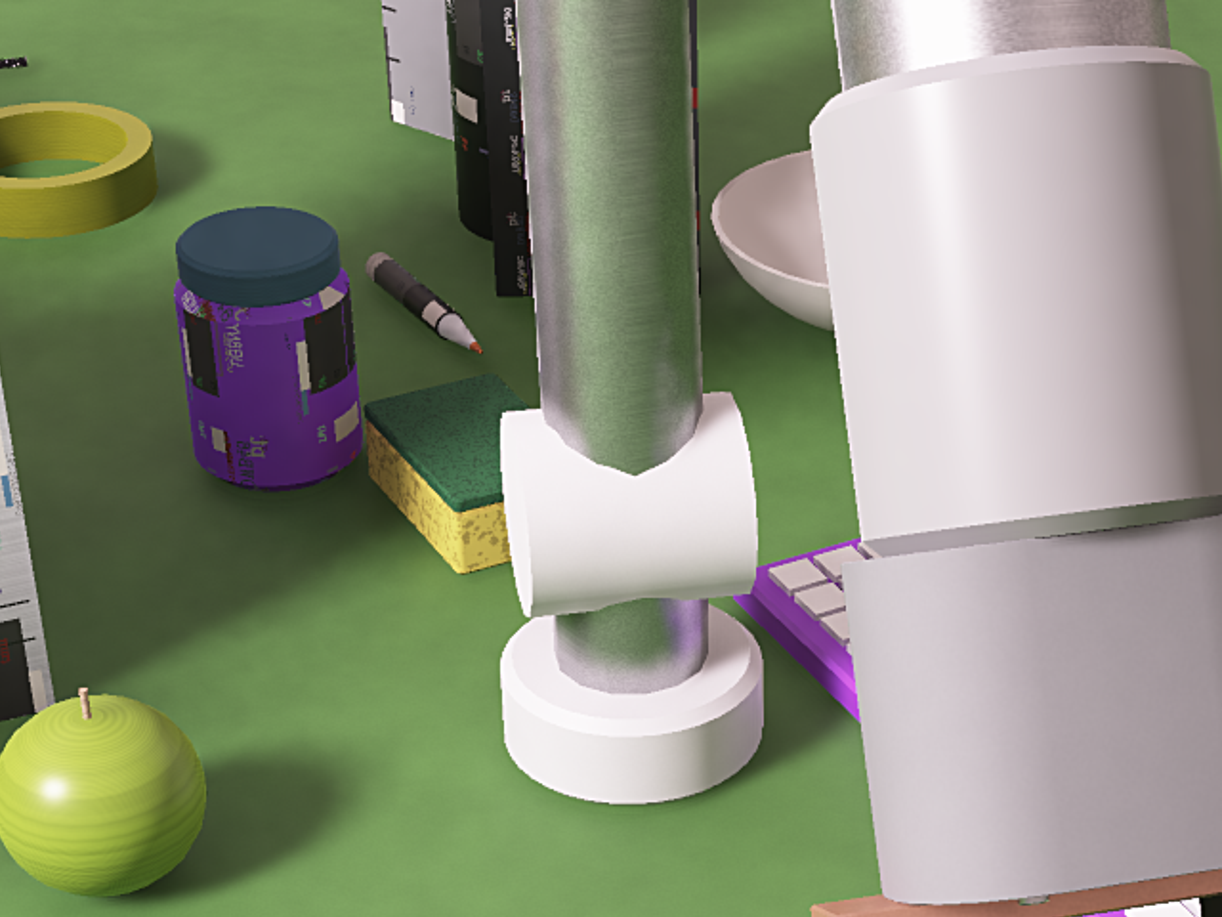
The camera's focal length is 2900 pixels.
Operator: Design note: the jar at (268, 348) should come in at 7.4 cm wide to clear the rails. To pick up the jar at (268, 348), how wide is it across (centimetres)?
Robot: Around 6.4 cm.
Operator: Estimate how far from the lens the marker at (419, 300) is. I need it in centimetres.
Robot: Around 123.9 cm.
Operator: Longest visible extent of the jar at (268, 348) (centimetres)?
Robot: Around 10.8 cm.
